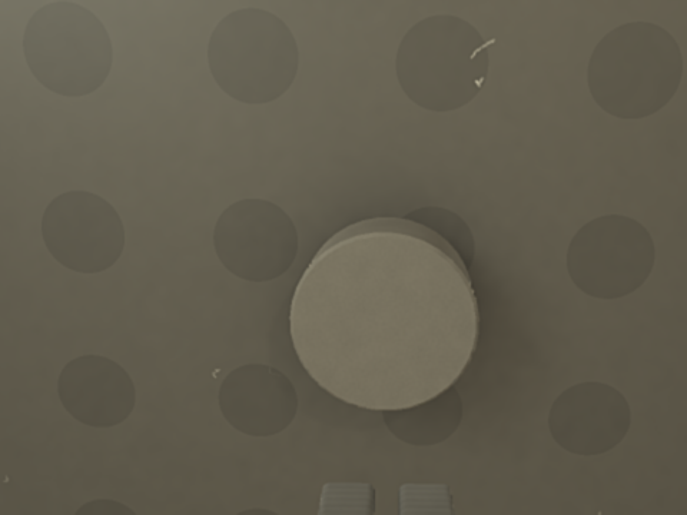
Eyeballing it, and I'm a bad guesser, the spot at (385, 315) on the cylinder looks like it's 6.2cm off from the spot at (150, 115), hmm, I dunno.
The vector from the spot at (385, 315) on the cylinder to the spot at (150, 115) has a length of 9.9cm.
